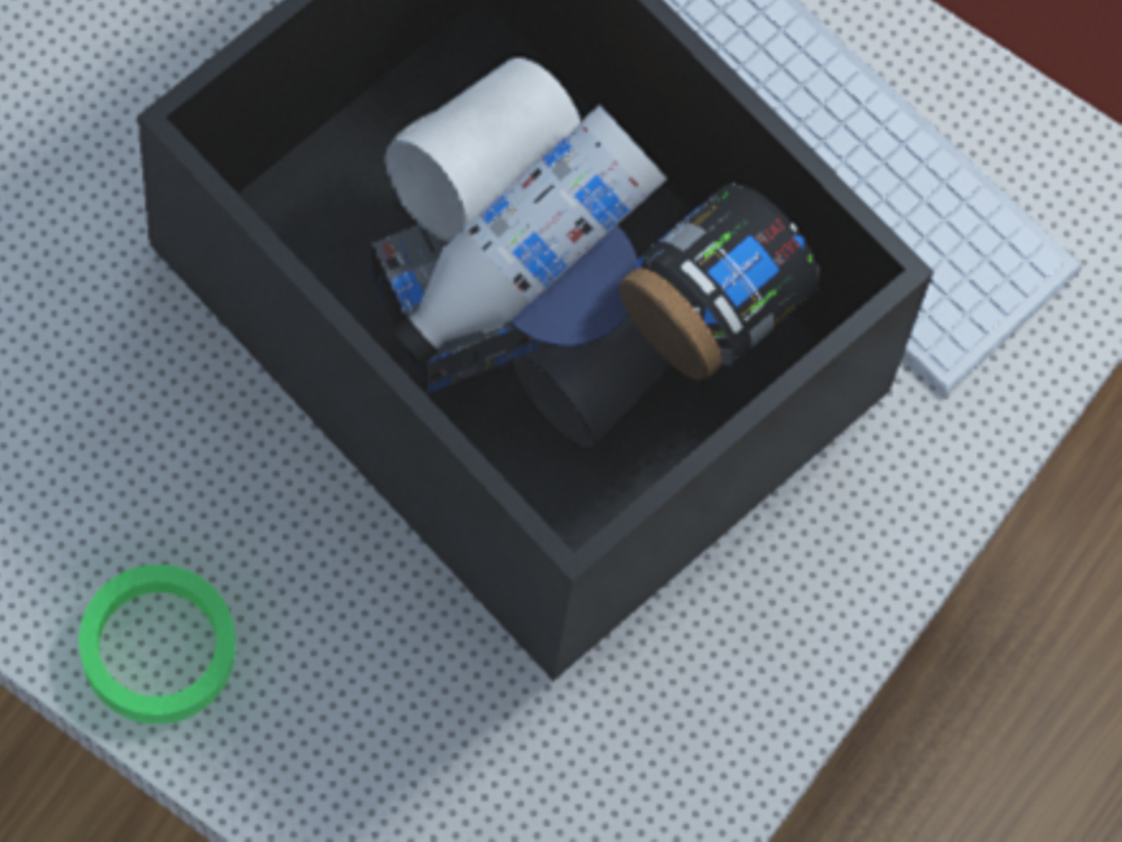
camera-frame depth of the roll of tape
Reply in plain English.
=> About 284 centimeters.
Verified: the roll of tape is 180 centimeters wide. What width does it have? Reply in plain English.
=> About 10 centimeters, going by the photo. Is 180 centimeters a typo?
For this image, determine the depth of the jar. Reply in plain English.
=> Its depth is about 273 centimeters.
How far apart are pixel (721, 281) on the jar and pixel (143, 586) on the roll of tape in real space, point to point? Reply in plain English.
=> Somewhere around 43 centimeters.
